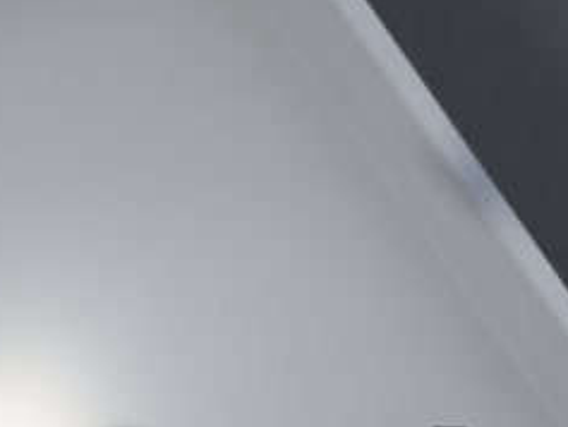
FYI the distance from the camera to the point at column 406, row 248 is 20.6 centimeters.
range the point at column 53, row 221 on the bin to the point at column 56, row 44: 4.5 centimeters
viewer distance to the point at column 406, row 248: 20.6 centimeters
